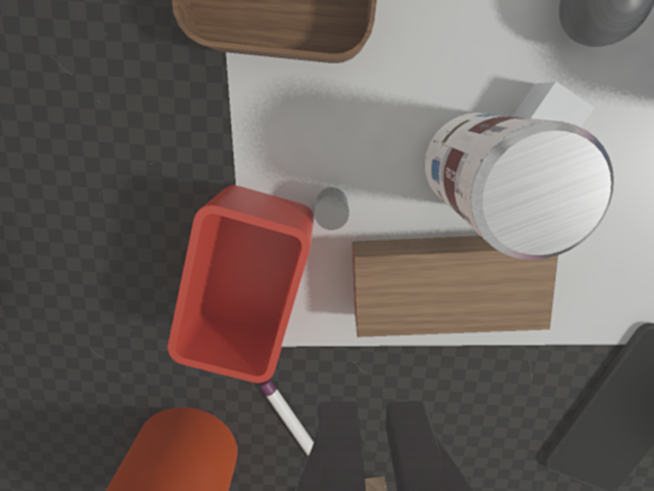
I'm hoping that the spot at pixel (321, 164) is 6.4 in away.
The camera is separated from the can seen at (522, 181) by 8.2 in.
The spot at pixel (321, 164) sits 12.9 in from the camera.
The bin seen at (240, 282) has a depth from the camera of 13.9 in.
